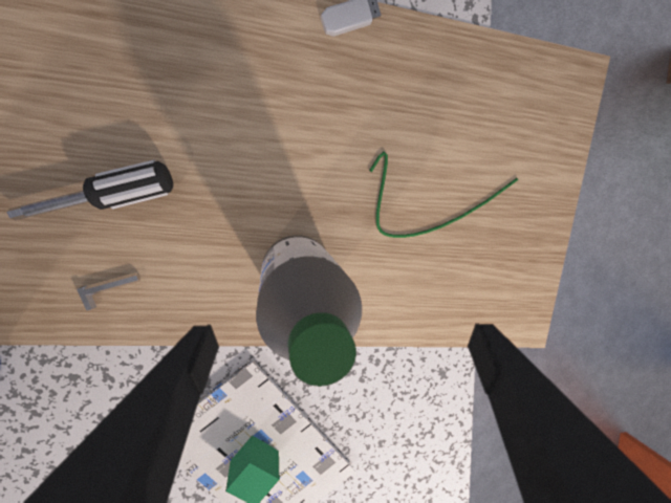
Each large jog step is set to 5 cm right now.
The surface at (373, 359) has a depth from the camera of 33 cm.
